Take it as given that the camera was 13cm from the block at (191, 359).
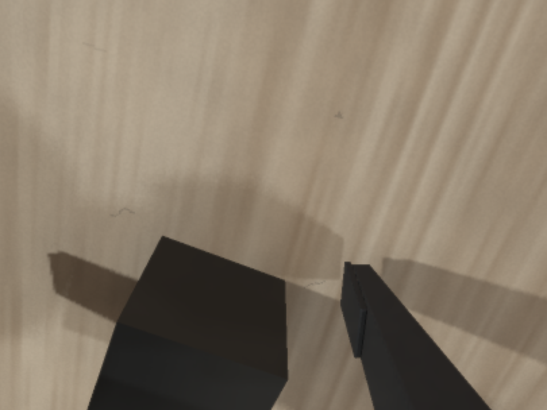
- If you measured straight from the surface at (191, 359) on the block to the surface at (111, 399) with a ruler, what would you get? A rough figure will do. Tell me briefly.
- Straight line: 3cm.
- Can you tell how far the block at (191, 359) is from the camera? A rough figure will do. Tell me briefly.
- 13cm.
